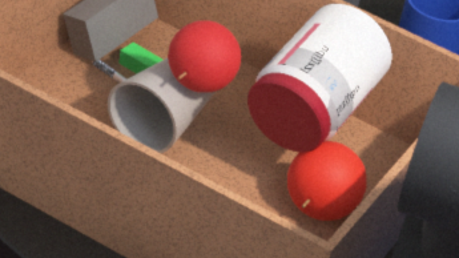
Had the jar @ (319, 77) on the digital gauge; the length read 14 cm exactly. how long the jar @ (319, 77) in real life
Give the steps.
Actual size = 14.0 cm (your figure)
Answer: 14.0 cm
